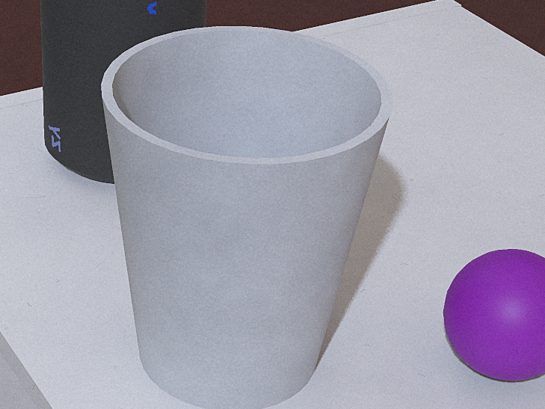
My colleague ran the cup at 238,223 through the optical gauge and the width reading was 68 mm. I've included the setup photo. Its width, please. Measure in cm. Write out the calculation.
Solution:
Physical size = 6.8 cm (your figure)
Answer: 6.8 cm
